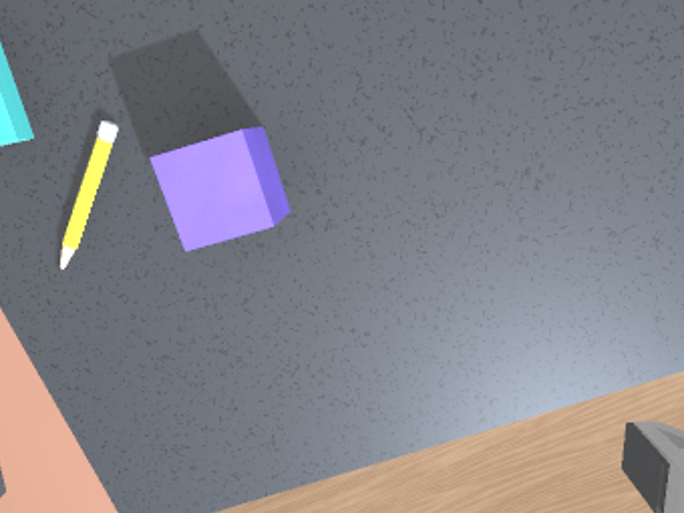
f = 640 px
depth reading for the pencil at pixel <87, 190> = 13 inches
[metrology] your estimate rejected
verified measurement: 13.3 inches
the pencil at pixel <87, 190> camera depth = 13.3 inches
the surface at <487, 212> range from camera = 12.9 inches
